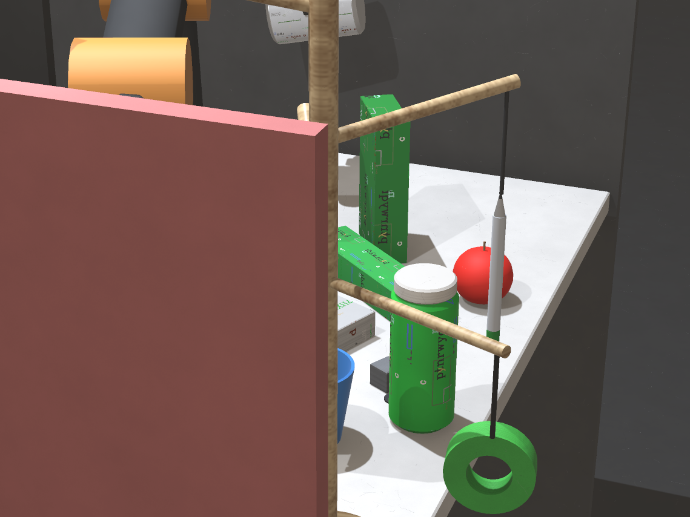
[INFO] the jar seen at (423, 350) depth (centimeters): 133.6
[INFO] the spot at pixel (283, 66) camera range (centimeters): 198.6
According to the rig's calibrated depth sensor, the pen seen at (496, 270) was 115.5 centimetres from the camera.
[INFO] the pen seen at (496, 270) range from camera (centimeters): 115.5
